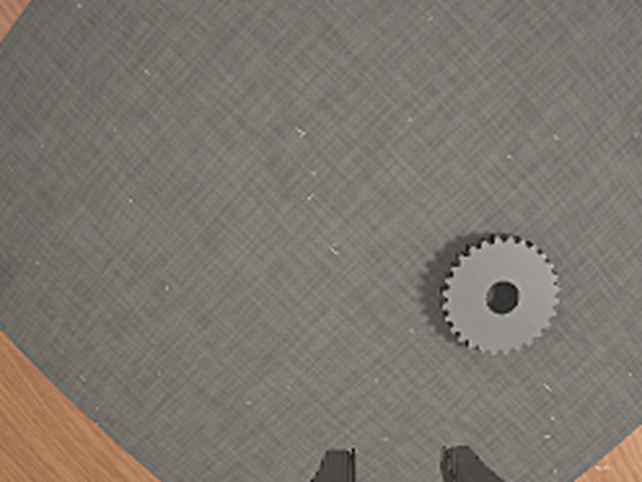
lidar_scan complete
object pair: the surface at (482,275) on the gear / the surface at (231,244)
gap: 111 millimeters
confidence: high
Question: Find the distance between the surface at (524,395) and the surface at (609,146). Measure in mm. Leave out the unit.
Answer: 125

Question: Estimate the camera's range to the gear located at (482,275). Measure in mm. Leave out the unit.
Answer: 228

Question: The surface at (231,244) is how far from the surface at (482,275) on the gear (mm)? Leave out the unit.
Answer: 111

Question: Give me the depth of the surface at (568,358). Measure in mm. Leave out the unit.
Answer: 242

